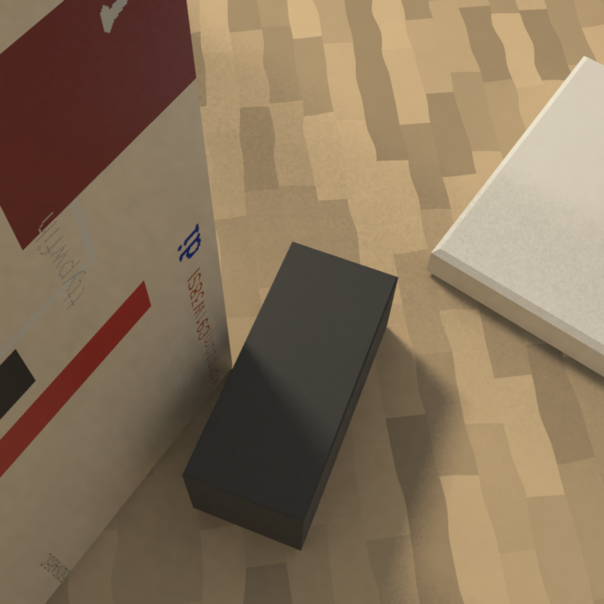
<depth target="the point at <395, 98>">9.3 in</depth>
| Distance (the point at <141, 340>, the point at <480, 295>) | 3.6 in |
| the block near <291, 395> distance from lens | 6.5 in |
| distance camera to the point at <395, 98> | 9.3 in |
